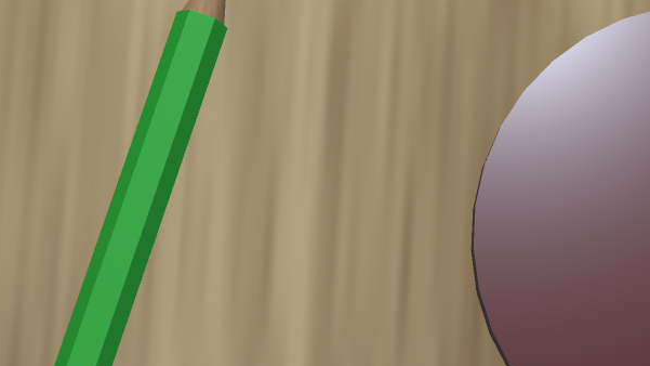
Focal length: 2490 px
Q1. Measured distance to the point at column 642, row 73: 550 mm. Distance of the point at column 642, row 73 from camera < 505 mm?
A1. no

